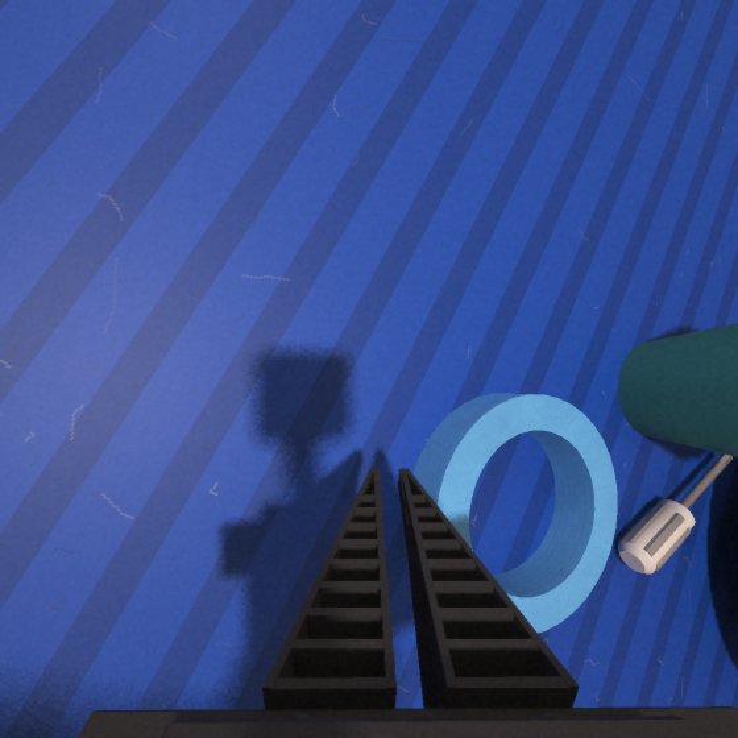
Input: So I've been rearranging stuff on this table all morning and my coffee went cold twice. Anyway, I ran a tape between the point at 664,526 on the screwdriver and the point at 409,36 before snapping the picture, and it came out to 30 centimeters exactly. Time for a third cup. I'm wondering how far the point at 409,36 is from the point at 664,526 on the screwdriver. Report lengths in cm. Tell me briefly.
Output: The stated value is 30 centimeters.
